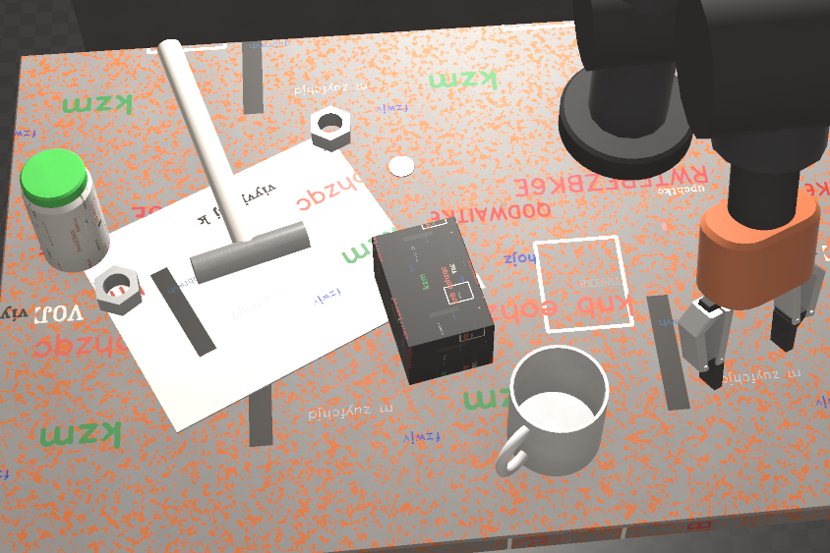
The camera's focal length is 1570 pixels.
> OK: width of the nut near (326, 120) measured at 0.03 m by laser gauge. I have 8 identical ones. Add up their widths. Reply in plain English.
It works out to 0.24 m.
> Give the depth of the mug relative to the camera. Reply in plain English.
Along the camera's viewing axis, the mug is 1.11 m out.
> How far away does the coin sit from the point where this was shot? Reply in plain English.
Relative to the camera, the coin sits at a depth of 1.24 m.
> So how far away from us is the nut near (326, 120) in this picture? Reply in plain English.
Along the camera's viewing axis, the nut near (326, 120) is 1.25 m out.
